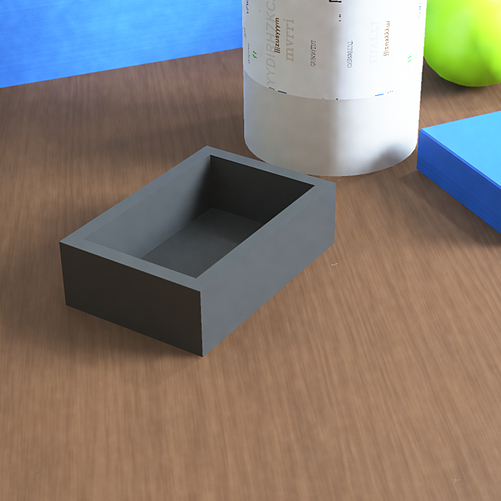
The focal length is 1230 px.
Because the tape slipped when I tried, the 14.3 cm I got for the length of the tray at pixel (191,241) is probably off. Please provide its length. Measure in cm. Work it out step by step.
Depth ~ 50.2 cm
Opposite edges: (101, 318), (316, 178)
Size in the image = sqrt((316 - 101)**2 + (318 - 178)**2) = 257 px
Physical size = depth * size in the image / focal length = 50.2 * 257 / 1230 = 10.5 cm
